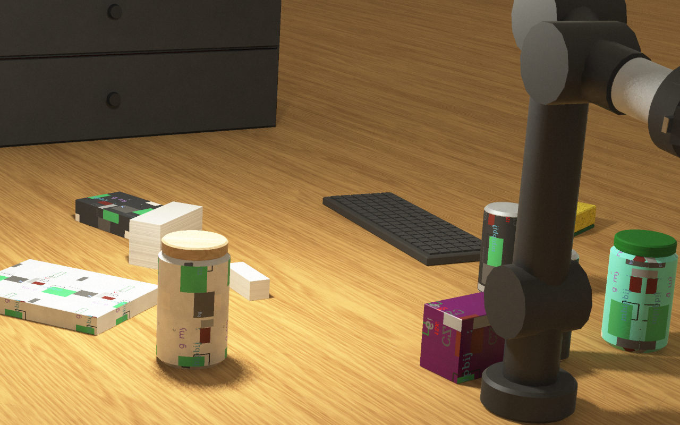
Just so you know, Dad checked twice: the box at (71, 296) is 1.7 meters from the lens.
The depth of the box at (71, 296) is 1.7 meters.
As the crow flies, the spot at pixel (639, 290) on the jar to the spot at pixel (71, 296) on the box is 0.7 meters.
